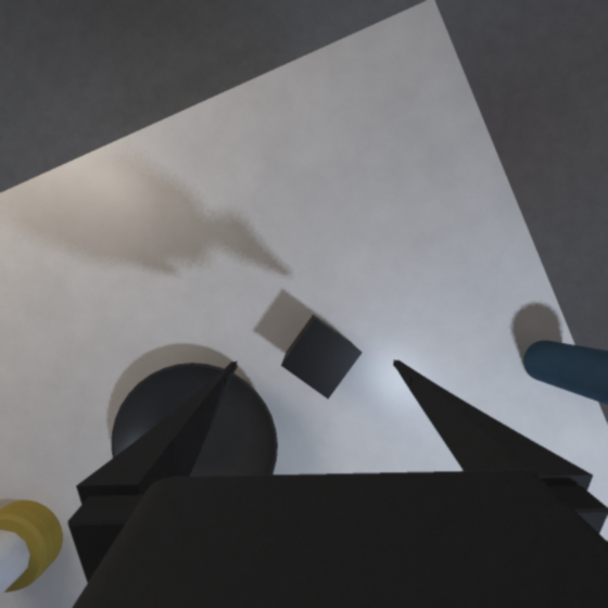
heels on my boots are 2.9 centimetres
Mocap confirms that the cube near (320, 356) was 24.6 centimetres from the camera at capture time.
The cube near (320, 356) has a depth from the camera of 24.6 centimetres.
